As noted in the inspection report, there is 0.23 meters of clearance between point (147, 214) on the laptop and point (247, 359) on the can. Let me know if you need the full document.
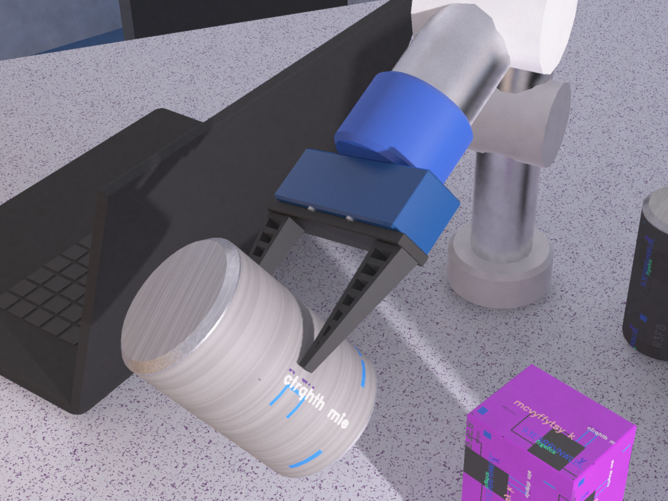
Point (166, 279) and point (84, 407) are 0.309 meters apart.
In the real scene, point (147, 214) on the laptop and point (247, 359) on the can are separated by 0.23 meters, point to point.
